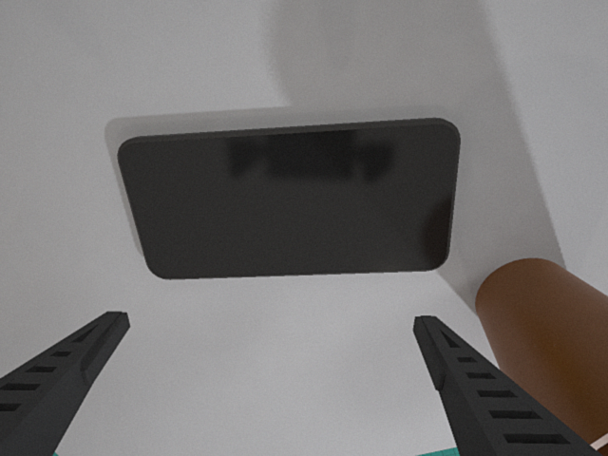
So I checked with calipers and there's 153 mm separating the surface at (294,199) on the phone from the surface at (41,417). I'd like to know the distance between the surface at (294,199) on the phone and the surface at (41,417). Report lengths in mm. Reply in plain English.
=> The 3D distance between the surface at (294,199) on the phone and the surface at (41,417) comes to 153 mm.
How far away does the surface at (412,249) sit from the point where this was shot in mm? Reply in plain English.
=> Along the camera's viewing axis, the surface at (412,249) is 228 mm out.
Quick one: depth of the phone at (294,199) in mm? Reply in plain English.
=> The camera is separated from the phone at (294,199) by 218 mm.
